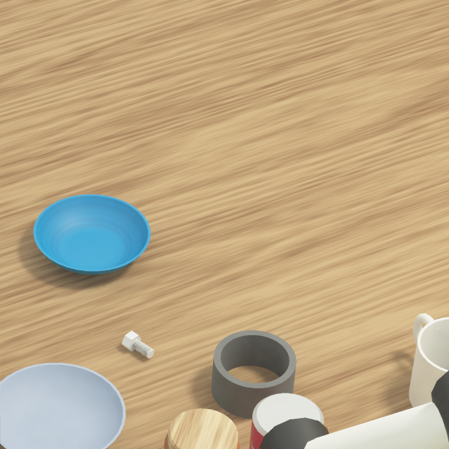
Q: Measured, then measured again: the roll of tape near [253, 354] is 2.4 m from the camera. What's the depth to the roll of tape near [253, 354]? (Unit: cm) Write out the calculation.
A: Distance ≈ 240.0 cm, as given
Answer: 240.0 cm
